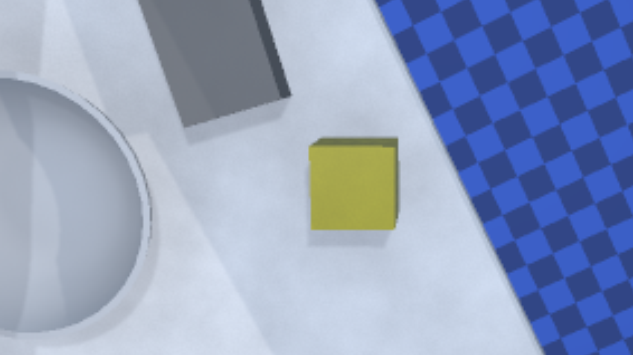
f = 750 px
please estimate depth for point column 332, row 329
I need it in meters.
Approximately 0.338 m
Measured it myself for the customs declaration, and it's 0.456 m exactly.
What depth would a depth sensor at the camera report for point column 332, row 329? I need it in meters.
0.456 m
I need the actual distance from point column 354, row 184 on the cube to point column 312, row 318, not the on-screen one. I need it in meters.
Approximately 0.107 m
